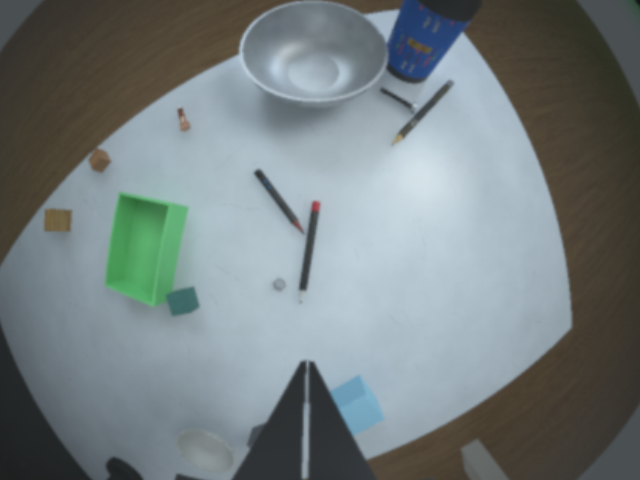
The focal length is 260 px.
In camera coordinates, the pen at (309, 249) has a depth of 0.271 m.
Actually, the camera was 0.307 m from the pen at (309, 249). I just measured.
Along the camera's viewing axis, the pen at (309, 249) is 0.307 m out.
